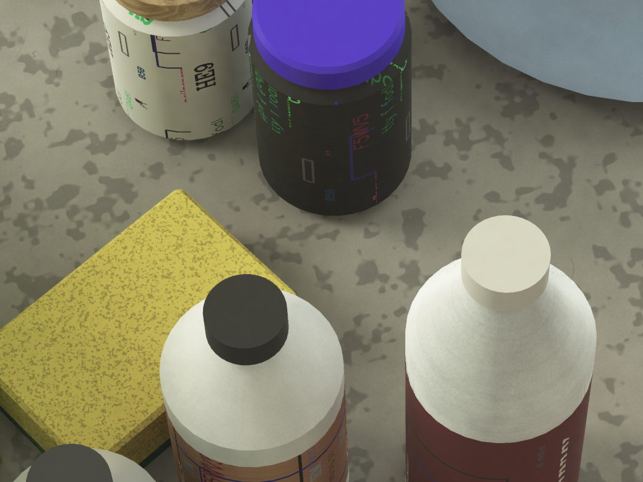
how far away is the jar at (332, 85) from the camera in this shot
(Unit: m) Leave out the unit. 1.011
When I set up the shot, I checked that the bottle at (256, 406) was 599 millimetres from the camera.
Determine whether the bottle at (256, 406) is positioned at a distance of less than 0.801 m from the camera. Yes.
